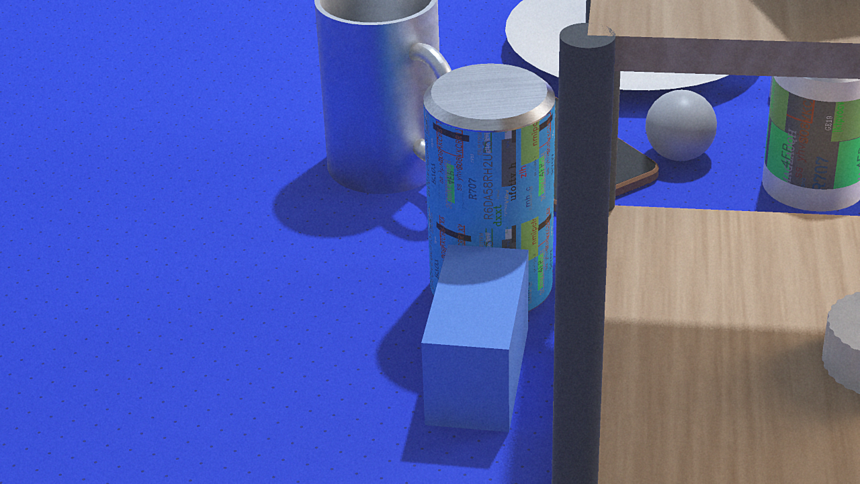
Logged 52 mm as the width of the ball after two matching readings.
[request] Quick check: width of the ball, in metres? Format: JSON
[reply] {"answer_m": 0.052}
